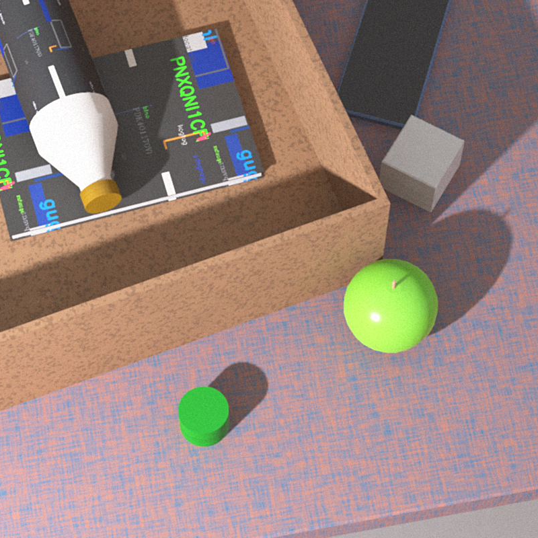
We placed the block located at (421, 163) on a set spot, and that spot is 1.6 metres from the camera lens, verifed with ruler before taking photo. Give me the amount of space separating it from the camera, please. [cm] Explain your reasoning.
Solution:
Depth = 160.0 cm (given)
So the depth is 160.0 cm.
